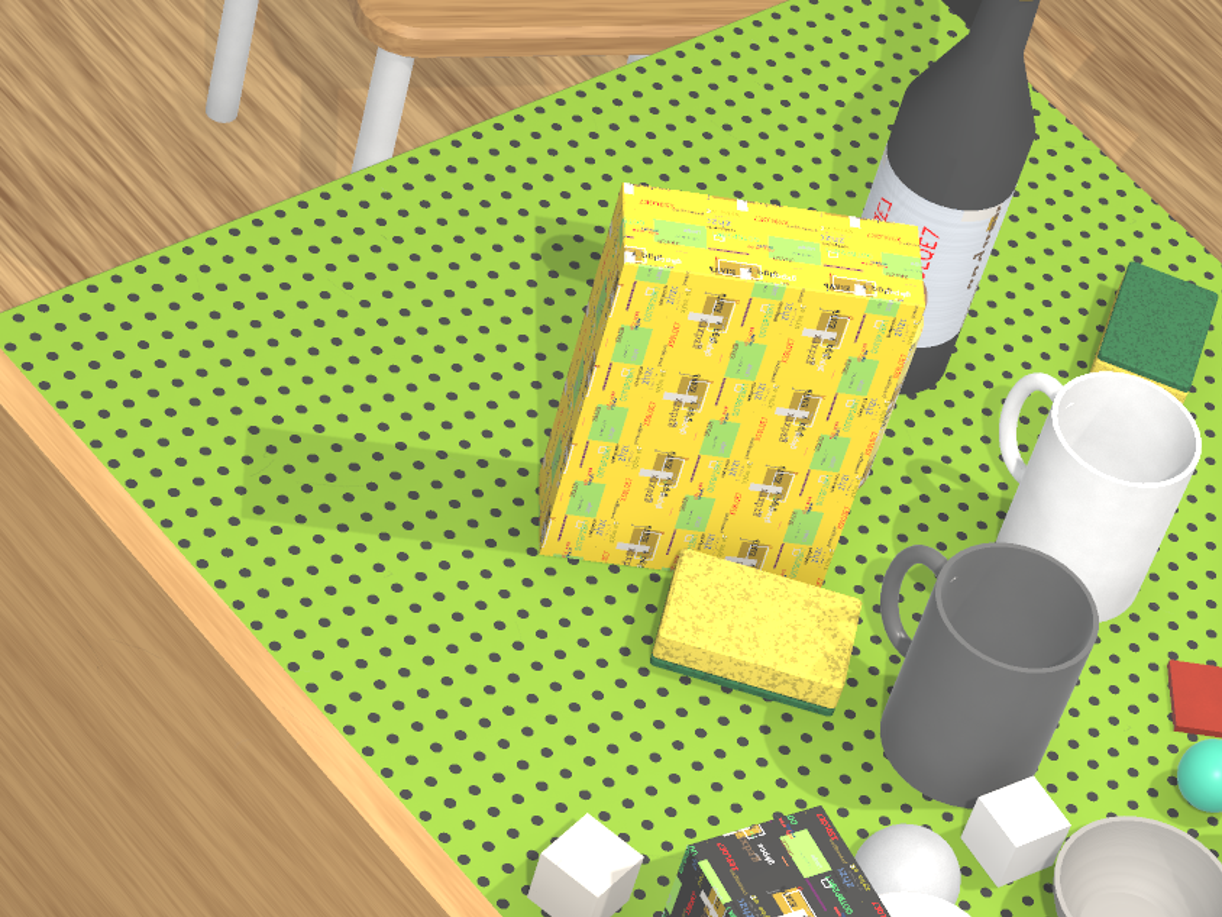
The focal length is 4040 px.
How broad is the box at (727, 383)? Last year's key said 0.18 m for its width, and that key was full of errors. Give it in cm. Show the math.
Depth ≈ 211.9 cm
Opposite edges: (569, 366), (885, 413)
Span in pixels = sqrt((885 - 569)^2 + (413 - 366)^2) = 319 px
Physical span = depth * span in pixels / focal length = 211.9 * 319 / 4040 = 16.7 cm
